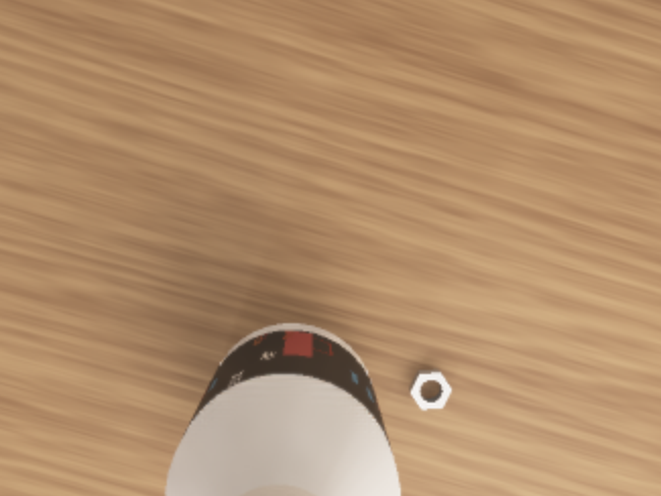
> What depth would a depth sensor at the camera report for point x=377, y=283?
approximately 13.2 in
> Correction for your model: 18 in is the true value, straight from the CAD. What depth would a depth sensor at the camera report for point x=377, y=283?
18 in
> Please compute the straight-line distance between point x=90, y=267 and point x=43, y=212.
approximately 1.3 in
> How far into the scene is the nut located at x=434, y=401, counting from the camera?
approximately 17.9 in
